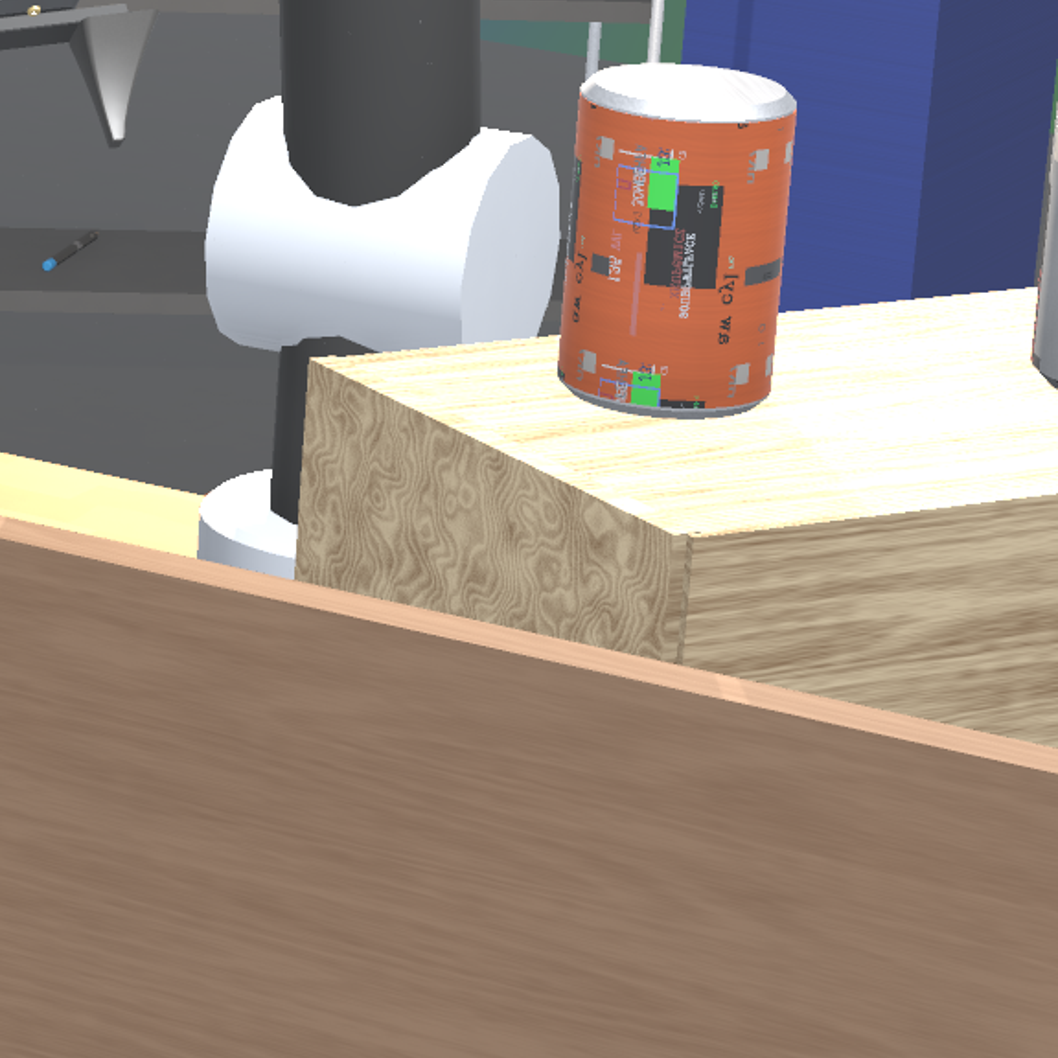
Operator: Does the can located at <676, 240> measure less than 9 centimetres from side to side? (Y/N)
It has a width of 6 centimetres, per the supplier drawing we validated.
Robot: Y
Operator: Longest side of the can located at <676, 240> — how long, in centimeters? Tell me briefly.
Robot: 10 centimetres end to end.
